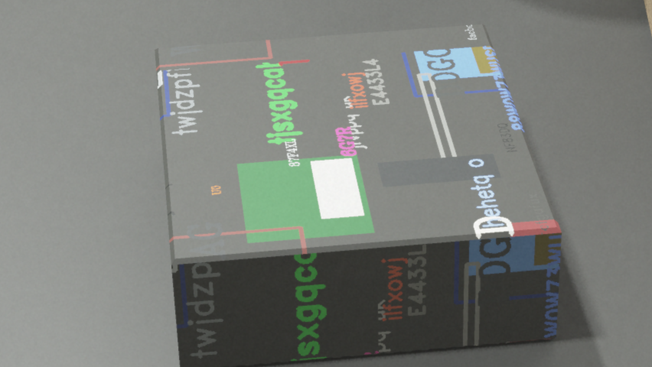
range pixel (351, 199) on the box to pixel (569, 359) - 0.053m
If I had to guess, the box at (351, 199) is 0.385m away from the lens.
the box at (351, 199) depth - 0.384m
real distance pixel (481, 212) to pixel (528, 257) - 0.013m
